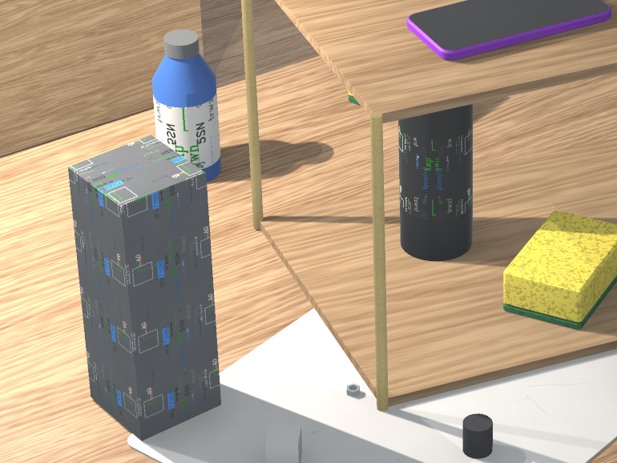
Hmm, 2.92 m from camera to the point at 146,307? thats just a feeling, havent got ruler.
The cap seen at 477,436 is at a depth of 1.82 m.
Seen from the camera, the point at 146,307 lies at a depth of 1.81 m.
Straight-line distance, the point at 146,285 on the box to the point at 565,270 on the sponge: 0.36 m.
